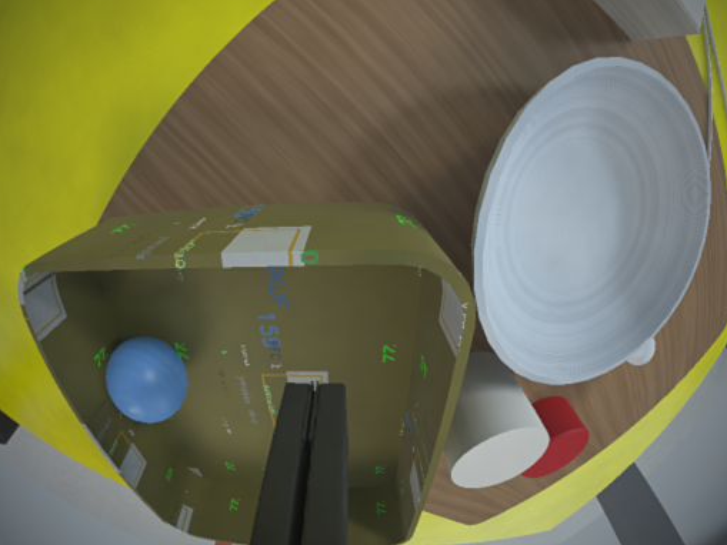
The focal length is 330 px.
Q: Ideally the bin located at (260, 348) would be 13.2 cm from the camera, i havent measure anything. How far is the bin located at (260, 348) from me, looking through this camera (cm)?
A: 14 cm
